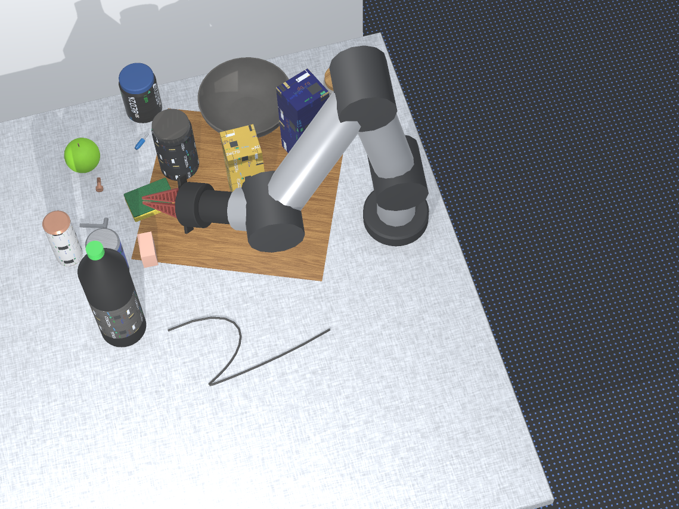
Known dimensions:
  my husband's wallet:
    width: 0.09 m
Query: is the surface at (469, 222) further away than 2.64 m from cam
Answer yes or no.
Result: Yes.
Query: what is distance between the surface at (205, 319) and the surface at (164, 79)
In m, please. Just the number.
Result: 0.78
